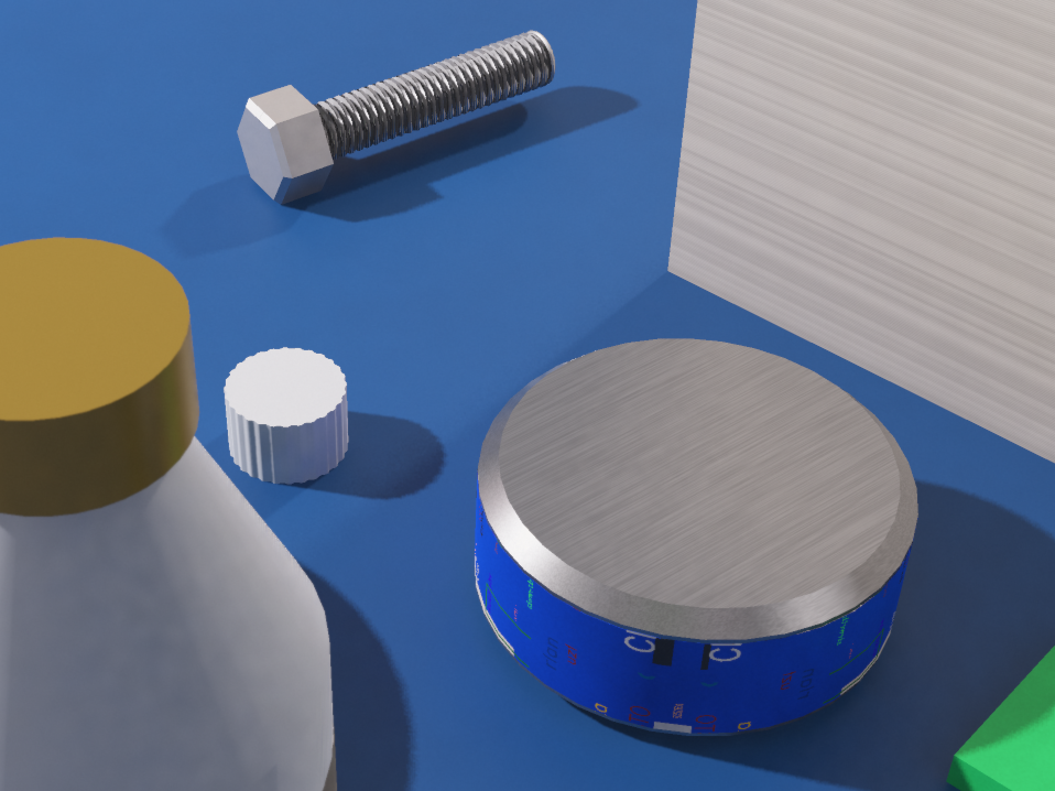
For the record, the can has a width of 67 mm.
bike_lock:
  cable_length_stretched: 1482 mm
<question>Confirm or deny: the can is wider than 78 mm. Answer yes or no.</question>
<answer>no</answer>
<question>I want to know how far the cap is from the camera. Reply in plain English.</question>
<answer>The camera sees the cap at a depth of 338 mm.</answer>
